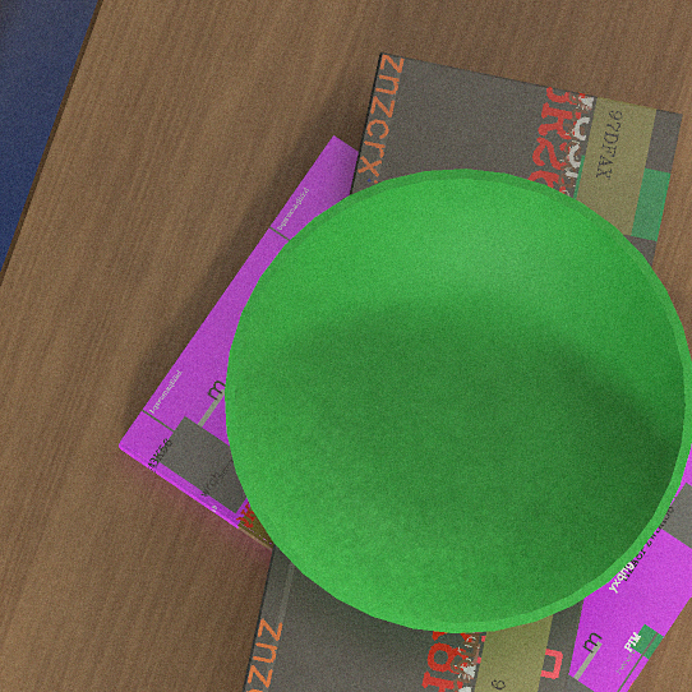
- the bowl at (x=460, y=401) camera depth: 1.32 m
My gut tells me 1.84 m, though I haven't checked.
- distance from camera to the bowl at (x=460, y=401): 1.32 m
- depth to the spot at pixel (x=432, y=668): 1.31 m
